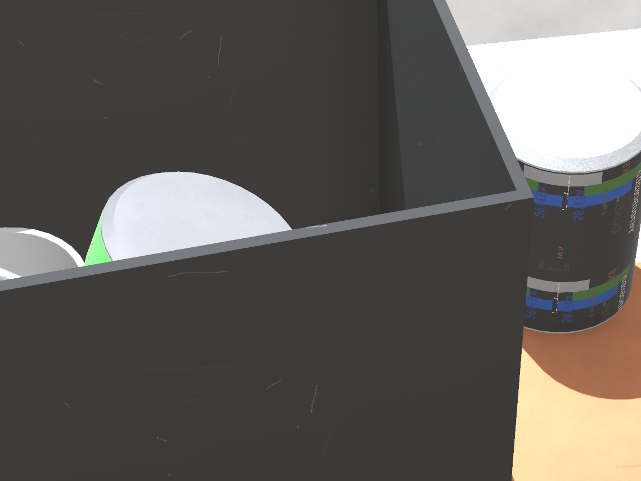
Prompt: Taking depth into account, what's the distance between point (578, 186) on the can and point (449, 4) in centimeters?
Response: 51.3

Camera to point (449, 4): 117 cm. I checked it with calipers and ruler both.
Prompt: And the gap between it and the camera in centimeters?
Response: 117

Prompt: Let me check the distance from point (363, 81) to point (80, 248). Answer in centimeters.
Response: 15.4

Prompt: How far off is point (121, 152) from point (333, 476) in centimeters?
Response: 20.3

